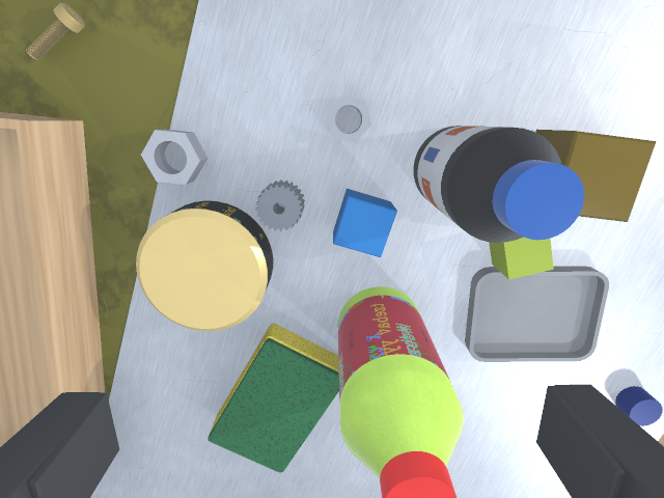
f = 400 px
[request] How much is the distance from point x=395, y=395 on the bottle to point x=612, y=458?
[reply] 4.6 inches
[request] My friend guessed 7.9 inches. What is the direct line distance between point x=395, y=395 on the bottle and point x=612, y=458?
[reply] 4.6 inches
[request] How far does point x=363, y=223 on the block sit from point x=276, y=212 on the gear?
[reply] 2.3 inches
